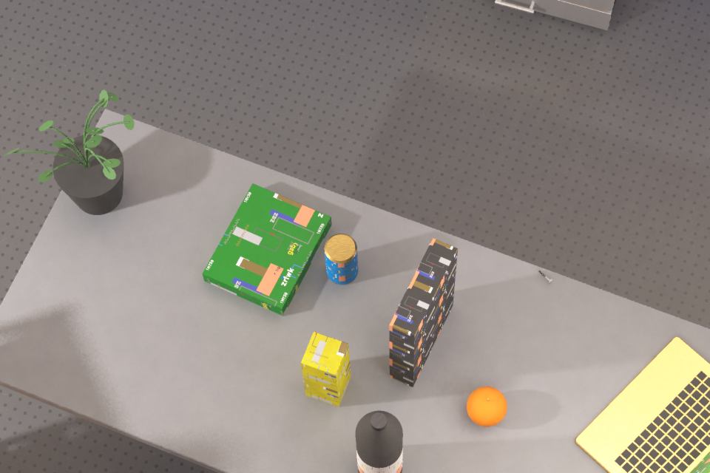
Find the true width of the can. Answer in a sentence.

The span of the can from edge to edge is 0.06 m.

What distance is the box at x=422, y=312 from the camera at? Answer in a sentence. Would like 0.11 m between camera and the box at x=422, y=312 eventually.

The distance between the lens and the box at x=422, y=312 is 3.07 m.

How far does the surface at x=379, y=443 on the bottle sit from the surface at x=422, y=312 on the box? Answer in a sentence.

The 3D distance between the surface at x=422, y=312 on the box and the surface at x=379, y=443 on the bottle comes to 0.26 m.

